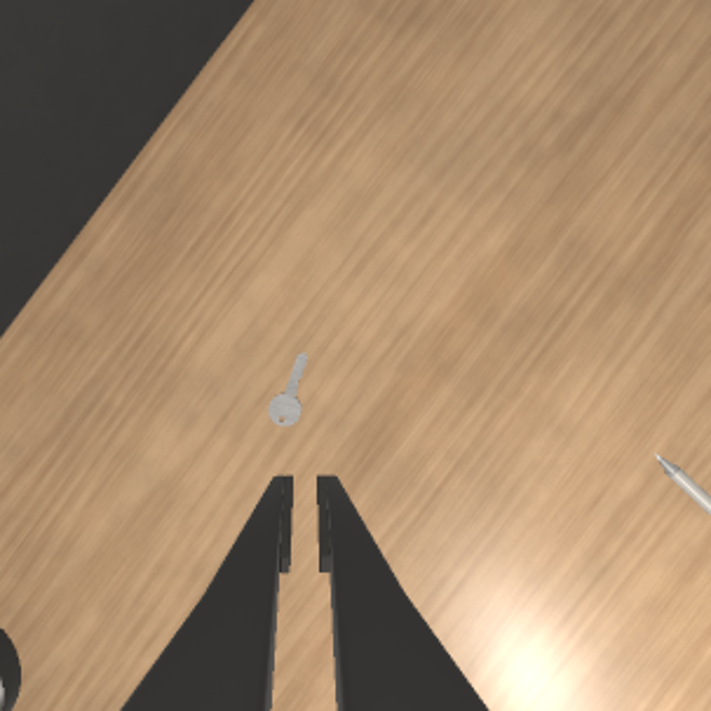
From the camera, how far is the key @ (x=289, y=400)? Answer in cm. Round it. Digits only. 30
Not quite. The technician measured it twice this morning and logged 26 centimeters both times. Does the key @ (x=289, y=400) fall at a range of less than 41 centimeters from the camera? yes
